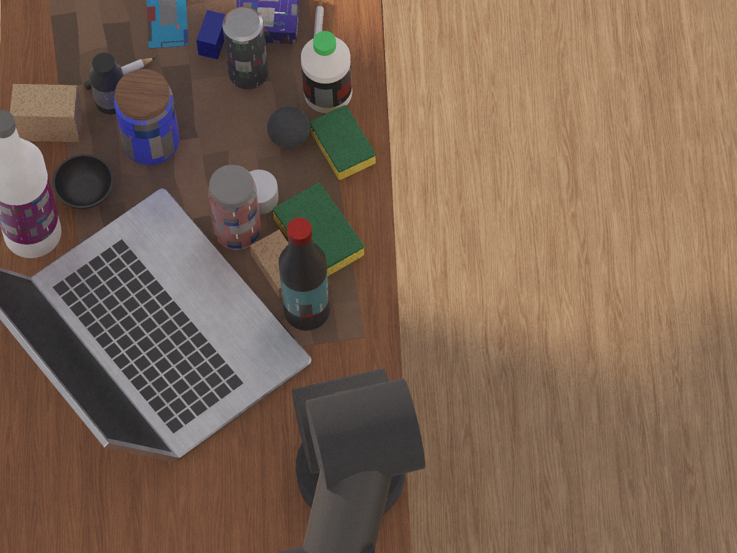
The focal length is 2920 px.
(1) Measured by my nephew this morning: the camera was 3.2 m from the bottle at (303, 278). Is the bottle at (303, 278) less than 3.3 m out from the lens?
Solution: Yes.
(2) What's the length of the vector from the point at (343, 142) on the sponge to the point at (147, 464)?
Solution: Roughly 0.4 m.
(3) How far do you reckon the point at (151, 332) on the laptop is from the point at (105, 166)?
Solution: Roughly 0.2 m.
